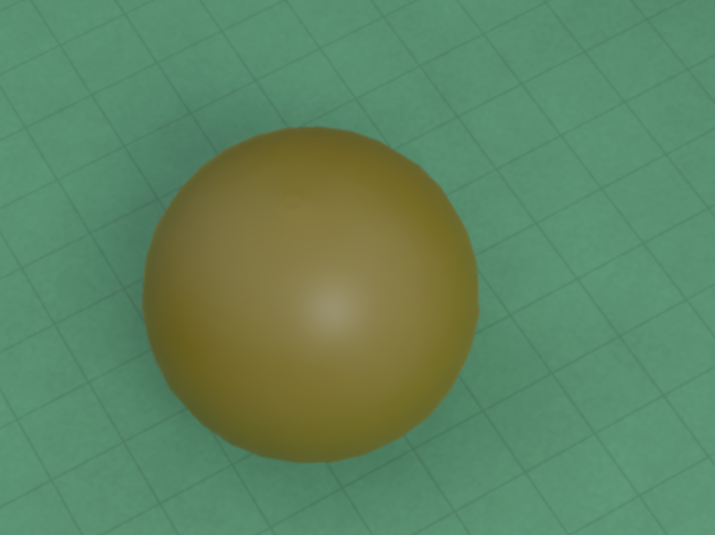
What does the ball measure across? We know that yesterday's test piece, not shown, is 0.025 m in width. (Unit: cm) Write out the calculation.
Distance ≈ 27.7 cm
Edge pixels: (142, 295), (478, 295)
Size in the image = 478 − 142 = 336 px
Focal length ≈ 2410 px
Actual size = distance × size in the image ÷ focal length = 27.7 × 336 ÷ 2410 = 3.9 cm
